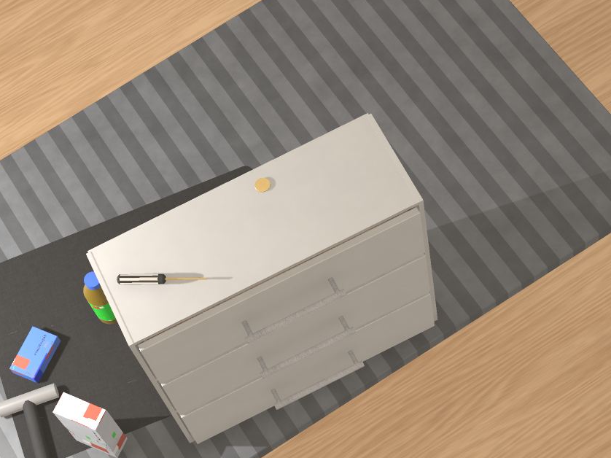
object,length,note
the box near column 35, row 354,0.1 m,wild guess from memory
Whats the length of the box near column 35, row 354 About 0.09 m
